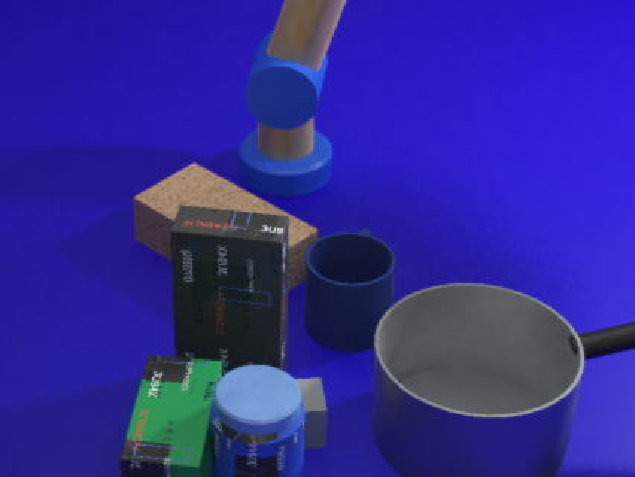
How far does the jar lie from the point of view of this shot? approximately 1164 millimetres
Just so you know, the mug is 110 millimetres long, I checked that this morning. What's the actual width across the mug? approximately 76 millimetres
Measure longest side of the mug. 110 millimetres
